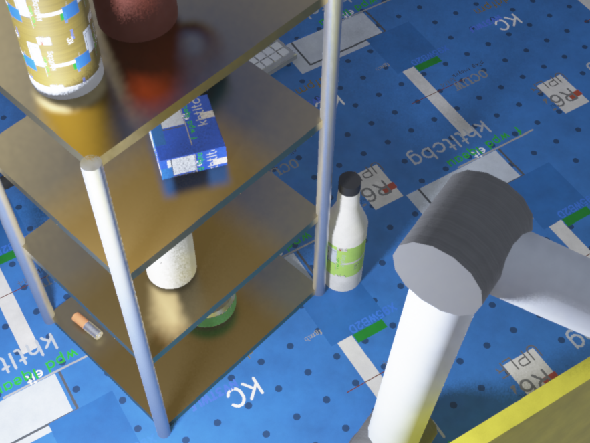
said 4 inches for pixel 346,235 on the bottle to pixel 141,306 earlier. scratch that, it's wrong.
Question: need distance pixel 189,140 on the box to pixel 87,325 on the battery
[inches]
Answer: 17 inches

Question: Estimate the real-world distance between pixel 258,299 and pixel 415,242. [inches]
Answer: 25.8 inches

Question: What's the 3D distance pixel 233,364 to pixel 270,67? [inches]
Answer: 22.8 inches

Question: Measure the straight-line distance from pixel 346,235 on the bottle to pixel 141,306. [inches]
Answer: 11.9 inches

